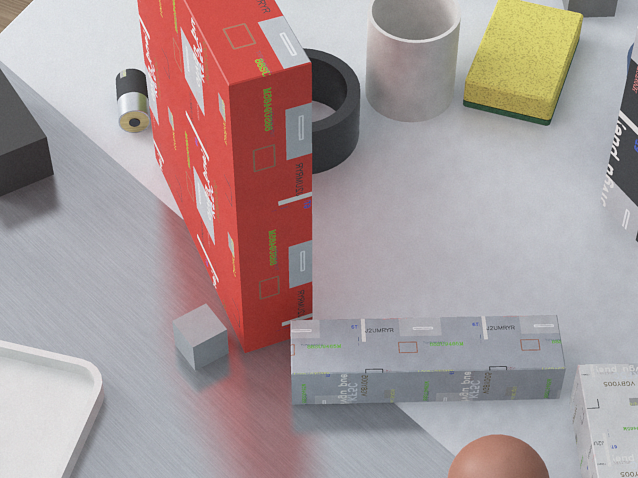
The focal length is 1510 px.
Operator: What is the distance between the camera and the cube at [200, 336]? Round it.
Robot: Depth: 106 centimeters.
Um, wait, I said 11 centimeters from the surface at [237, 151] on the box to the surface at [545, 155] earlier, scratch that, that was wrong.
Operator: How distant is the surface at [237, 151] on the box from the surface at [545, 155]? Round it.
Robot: 37 centimeters or so.
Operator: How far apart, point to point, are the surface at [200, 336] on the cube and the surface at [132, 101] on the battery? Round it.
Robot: Just about 25 centimeters.
